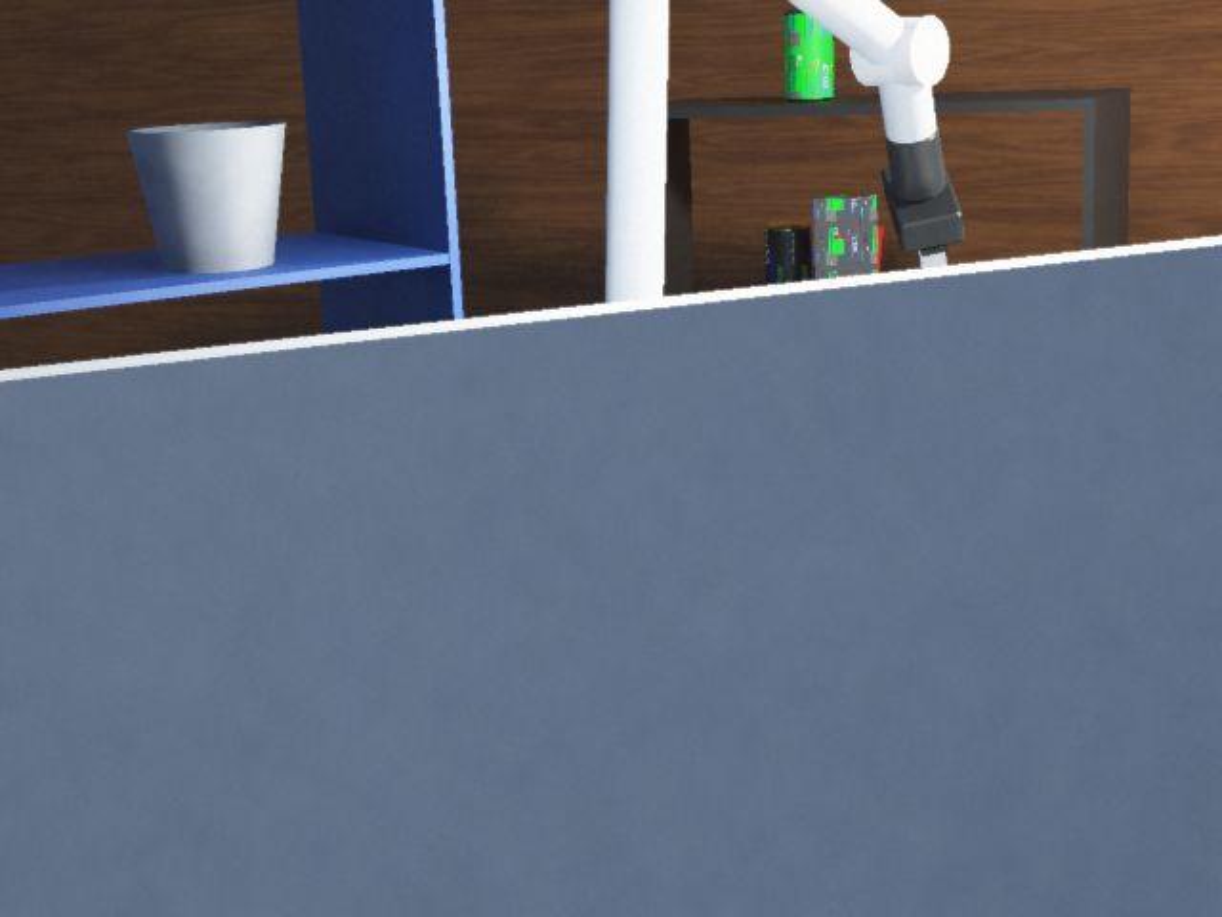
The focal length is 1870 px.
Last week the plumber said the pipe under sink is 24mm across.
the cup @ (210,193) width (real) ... 70mm
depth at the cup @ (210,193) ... 988mm
